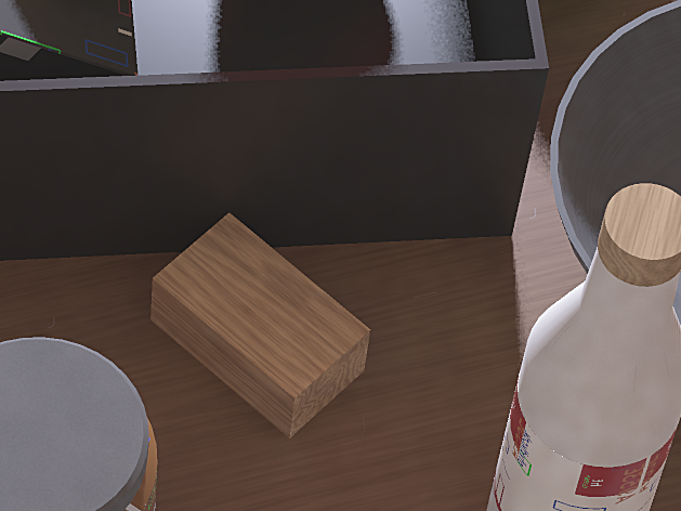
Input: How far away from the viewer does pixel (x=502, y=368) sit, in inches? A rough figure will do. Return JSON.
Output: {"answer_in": 51}
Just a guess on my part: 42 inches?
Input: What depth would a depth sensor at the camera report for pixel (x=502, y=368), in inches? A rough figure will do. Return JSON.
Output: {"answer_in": 51}
